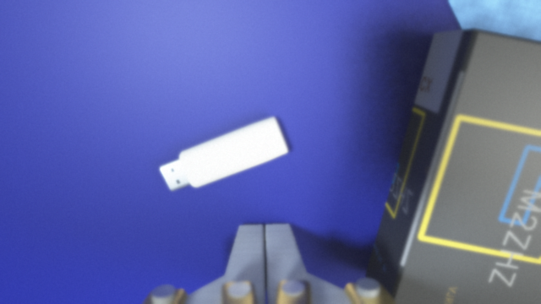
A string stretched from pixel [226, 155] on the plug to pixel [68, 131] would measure 4.8 cm.
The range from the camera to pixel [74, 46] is 10.6 cm.
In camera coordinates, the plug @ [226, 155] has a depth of 10.5 cm.
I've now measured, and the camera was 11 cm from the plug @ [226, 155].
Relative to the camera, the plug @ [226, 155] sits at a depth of 11 cm.
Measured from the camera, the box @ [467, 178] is 8.8 cm away.
